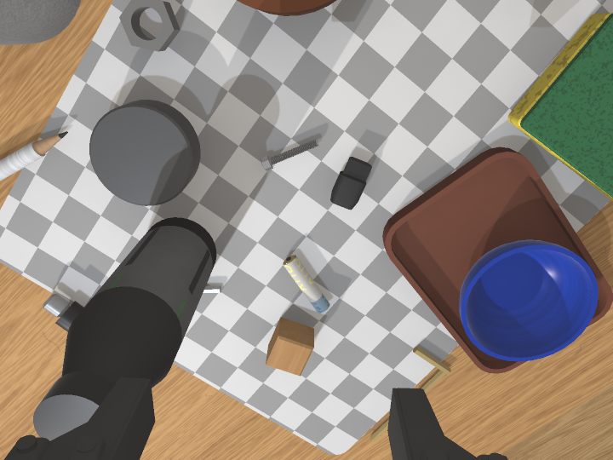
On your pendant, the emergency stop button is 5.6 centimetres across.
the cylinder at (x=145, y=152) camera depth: 27.7 centimetres
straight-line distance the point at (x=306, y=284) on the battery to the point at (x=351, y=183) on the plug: 7.5 centimetres
